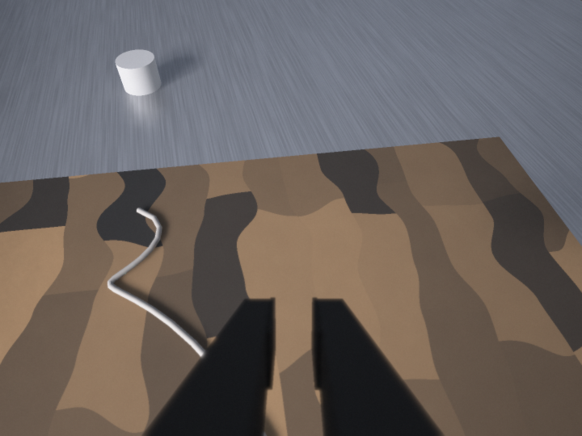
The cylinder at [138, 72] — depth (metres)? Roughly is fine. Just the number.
0.34

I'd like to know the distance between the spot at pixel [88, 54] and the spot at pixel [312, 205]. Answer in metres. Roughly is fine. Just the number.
0.3

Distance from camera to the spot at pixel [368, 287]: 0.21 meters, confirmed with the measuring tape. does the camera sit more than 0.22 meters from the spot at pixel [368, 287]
Nope

